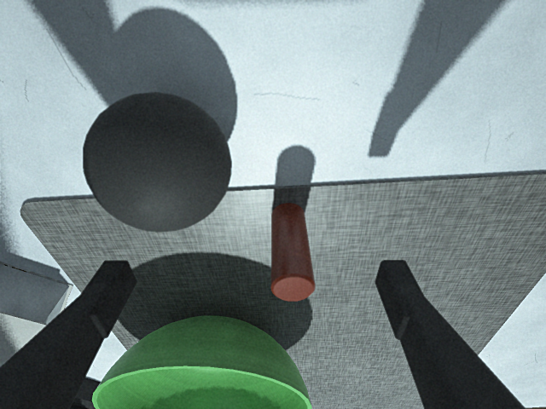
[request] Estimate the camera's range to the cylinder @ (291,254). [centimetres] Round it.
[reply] 13 cm
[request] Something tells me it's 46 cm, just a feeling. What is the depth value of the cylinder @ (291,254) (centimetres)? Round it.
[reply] 13 cm
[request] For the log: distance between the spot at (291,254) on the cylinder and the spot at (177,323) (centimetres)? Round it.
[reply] 13 cm
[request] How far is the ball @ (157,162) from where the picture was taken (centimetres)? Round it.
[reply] 9 cm
